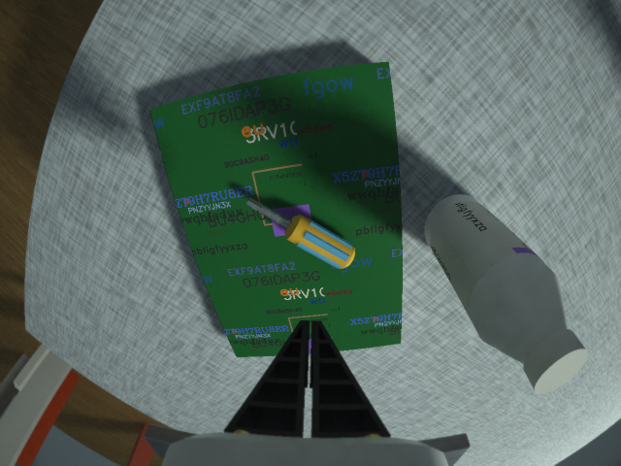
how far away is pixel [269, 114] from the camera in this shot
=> 17.5 centimeters
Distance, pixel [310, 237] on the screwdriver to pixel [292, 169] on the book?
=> 4.4 centimeters
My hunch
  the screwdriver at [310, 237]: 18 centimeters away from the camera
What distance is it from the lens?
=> 19 centimeters
